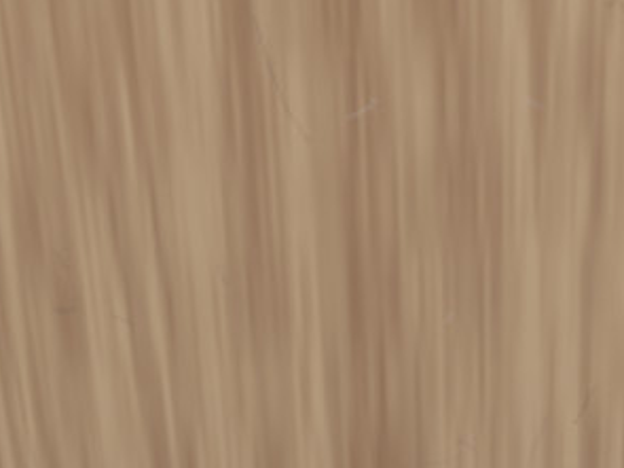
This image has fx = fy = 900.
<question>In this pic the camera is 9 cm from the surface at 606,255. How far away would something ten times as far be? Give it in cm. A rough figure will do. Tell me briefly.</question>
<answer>That would be 90 cm.</answer>
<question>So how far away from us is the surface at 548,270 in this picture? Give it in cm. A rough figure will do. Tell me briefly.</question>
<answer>That's 9 cm.</answer>
